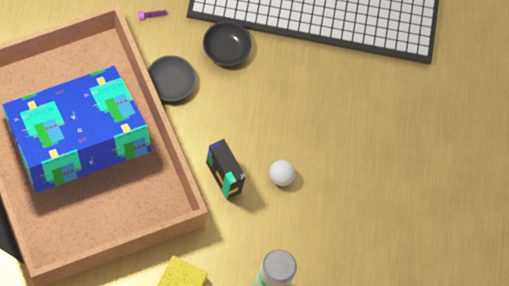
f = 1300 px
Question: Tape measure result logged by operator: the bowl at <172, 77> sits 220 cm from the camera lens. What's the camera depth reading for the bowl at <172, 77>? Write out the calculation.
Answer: Depth = 220.0 cm (from the question)
No estimate is needed, so the answer is 220.0 cm.
